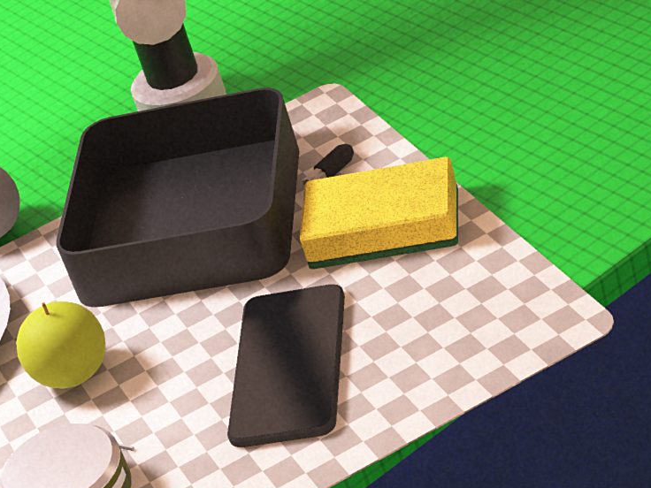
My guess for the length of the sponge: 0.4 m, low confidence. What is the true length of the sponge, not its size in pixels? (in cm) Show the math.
Distance from the camera ≈ 144.1 cm
Edge pixels: (301, 226), (457, 200)
Size in pixels = √((457 − 301)² + (226 − 200)²) = 158 px
Focal length ≈ 1960 px
Actual size = distance from the camera × size in pixels / focal length = 144.1 × 158 / 1960 = 11.6 cm
